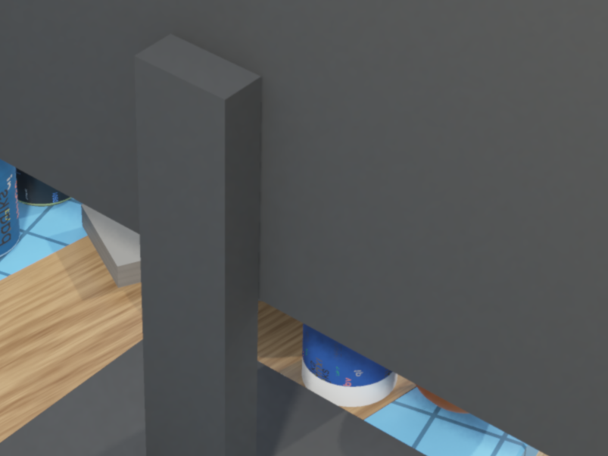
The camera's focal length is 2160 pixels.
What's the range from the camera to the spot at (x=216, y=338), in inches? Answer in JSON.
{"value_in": 41.5}

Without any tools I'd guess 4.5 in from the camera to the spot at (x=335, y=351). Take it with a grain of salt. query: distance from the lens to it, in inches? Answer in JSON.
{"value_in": 47.2}

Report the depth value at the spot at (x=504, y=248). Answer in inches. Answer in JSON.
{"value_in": 36.7}

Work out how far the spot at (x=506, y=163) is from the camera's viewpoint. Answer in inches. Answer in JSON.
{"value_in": 35.7}

